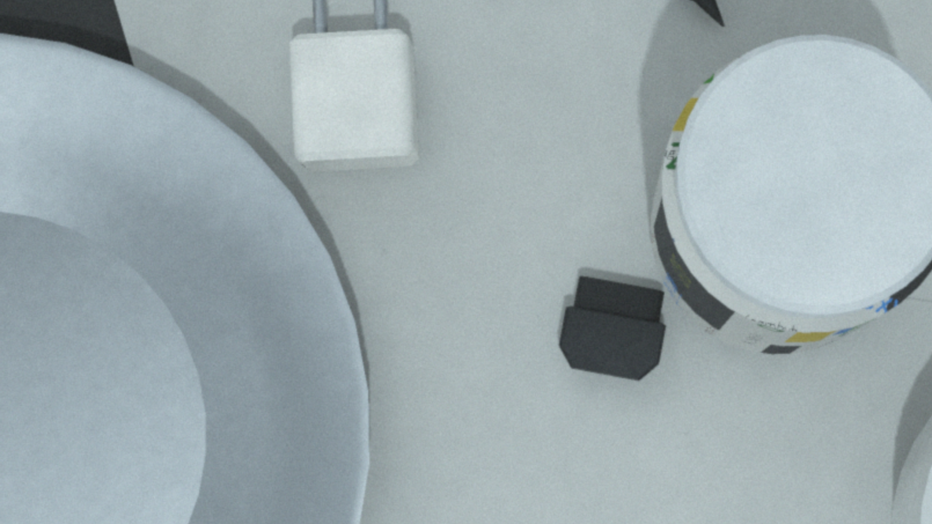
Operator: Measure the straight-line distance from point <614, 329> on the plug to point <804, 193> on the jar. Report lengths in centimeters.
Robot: 10.9cm
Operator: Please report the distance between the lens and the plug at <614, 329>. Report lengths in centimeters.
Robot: 56.1cm
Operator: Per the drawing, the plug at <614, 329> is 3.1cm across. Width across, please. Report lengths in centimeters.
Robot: 3.1cm
